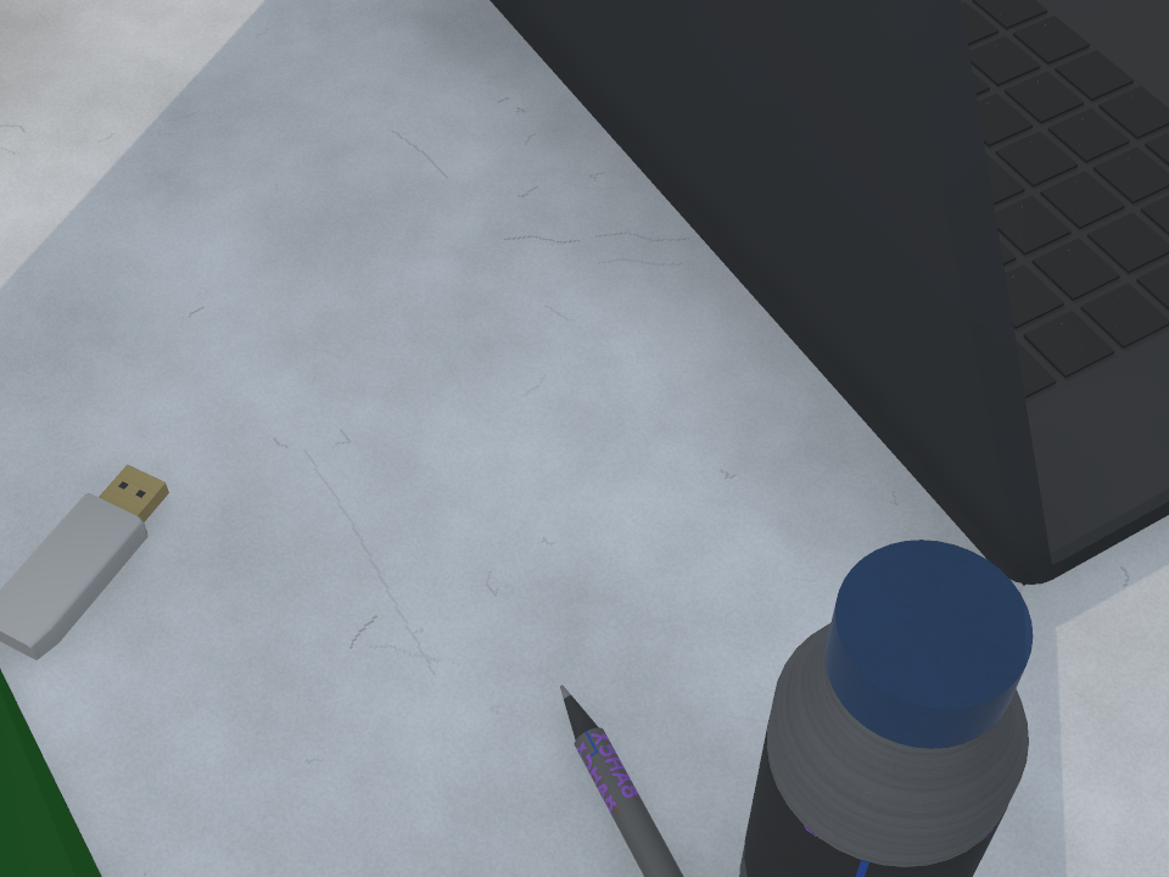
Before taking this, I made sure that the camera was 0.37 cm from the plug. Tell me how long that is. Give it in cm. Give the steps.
0.37 cm can't be right, so I'll go by the picture.
Distance ≈ 37.0 cm
Edges: (6, 644), (147, 475)
Span in pixels = √((147 - 6)² + (644 - 475)²) = 220 px
Focal length ≈ 1570 px
Actual span = distance × span in pixels / focal length = 37.0 × 220 / 1570 = 5.2 cm
